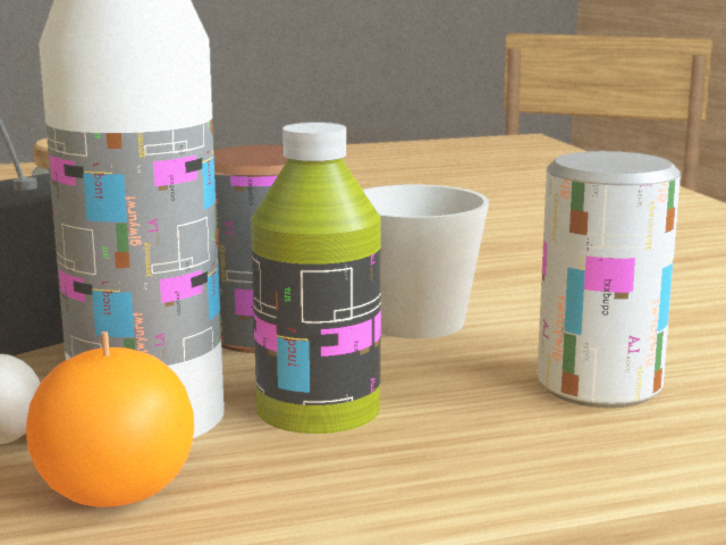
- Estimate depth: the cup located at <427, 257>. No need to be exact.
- 26 inches
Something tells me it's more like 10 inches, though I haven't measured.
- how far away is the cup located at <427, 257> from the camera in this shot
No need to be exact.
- 26 inches
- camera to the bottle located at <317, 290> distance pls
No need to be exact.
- 21 inches
